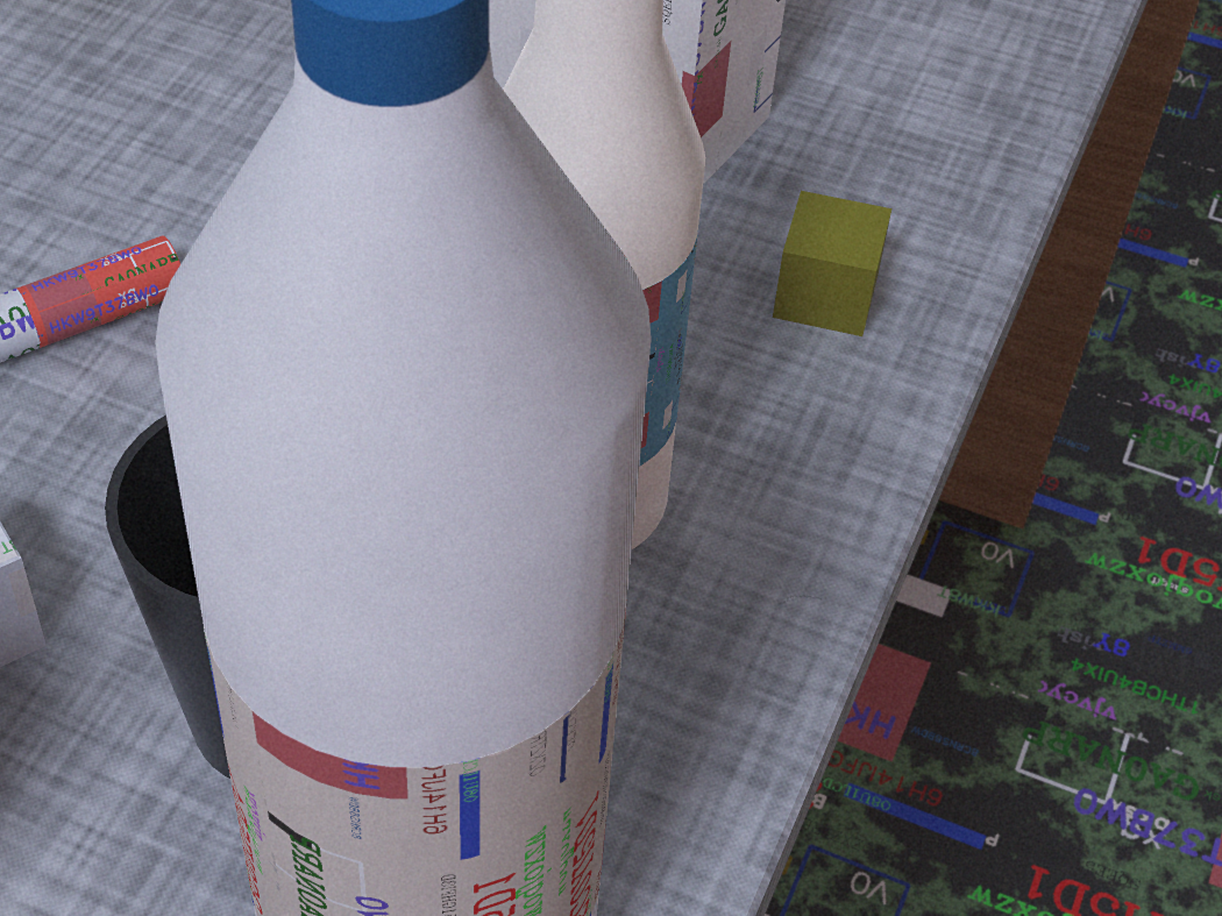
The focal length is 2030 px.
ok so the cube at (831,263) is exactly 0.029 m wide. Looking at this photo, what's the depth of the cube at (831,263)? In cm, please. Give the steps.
True span = 2.9 cm (your figure)
Edge pixels: (782, 252), (878, 273)
Span in pixels = sqrt((878 - 782)^2 + (273 - 252)^2) = 98 px
Distance = focal length * true span / span in pixels = 2030 * 2.9 / 98 = 60.1 cm
